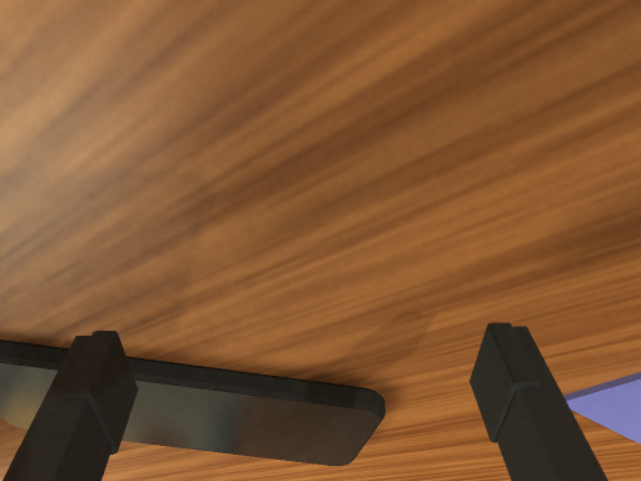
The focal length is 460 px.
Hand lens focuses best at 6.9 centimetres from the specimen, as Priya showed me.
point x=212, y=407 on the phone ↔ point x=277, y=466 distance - 10.6 centimetres
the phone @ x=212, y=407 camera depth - 17.8 centimetres
